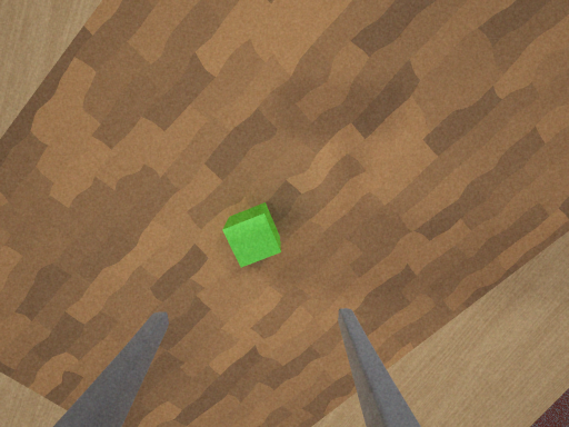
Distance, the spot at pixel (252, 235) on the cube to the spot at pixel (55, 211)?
14 cm
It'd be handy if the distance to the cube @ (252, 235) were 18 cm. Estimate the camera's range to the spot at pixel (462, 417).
25 cm
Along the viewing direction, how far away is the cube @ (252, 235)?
16 cm
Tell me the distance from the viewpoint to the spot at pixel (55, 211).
18 cm
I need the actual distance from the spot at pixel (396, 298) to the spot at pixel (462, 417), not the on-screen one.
15 cm
